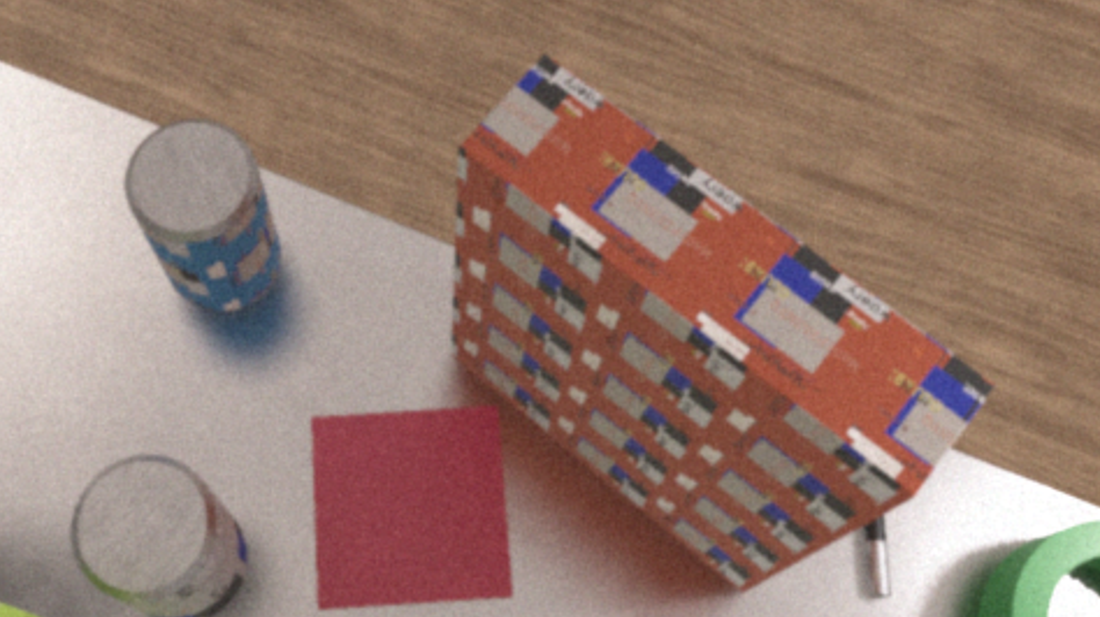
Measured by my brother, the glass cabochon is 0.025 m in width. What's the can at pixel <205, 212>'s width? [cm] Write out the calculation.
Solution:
Depth ≈ 70.5 cm
Endpoints: (150, 243), (264, 186)
Size in the image = √((264 - 150)² + (243 - 186)²) = 127 px
Focal length ≈ 1440 px
Real size = depth × size in the image / focal length = 70.5 × 127 / 1440 = 6.2 cm
